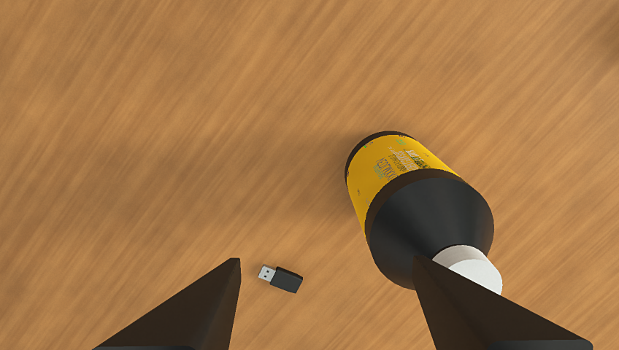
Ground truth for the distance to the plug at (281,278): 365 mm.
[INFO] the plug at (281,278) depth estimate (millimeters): 365
